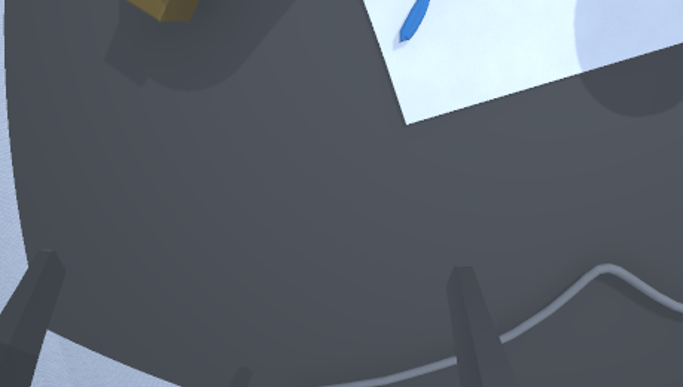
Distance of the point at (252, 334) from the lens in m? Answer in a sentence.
Along the camera's viewing axis, the point at (252, 334) is 0.279 m out.
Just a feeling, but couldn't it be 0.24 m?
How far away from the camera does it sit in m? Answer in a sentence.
The depth of the point at (252, 334) is 0.279 m.
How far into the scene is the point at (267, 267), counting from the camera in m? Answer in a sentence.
The range from the camera to the point at (267, 267) is 0.26 m.
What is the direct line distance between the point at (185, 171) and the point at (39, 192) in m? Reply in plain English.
Straight-line distance, the point at (185, 171) to the point at (39, 192): 0.133 m.
